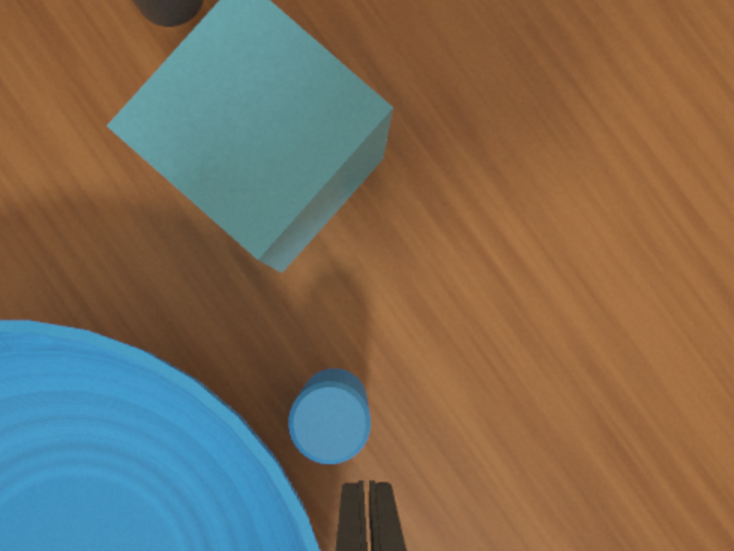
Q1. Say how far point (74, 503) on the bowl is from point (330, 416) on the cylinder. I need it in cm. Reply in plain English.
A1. About 10.3 centimetres.

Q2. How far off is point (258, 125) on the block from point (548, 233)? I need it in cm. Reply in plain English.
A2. It comes to 11 centimetres.

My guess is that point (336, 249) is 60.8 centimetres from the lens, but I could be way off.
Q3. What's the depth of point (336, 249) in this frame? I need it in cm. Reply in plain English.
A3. Looks like 20.9 centimetres.

